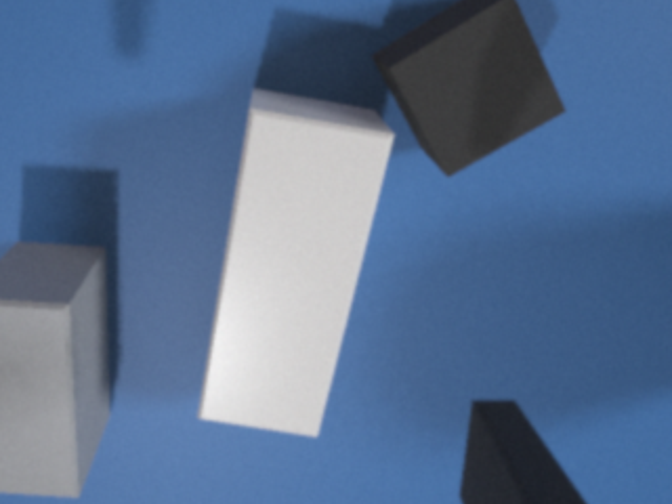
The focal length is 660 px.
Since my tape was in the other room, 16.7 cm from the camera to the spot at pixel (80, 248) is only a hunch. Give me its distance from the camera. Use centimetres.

about 22.3 cm

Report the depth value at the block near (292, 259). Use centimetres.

about 19.3 cm

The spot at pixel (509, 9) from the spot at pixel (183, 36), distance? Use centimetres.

about 9.7 cm

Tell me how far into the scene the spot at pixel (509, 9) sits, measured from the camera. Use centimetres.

about 17.7 cm

